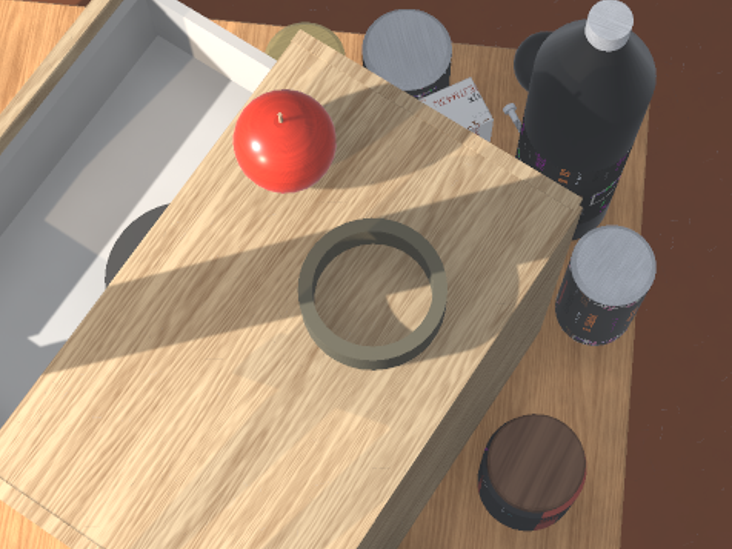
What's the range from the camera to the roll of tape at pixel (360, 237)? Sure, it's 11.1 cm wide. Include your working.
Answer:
True size = 11.1 cm (from the question)
Endpoints: (299, 294), (446, 294)
Apparent size = 446 - 299 = 147 px
Focal length ≈ 1400 px
Depth = focal length * true size / apparent size = 1400 * 11.1 / 147 = 105.7 cm
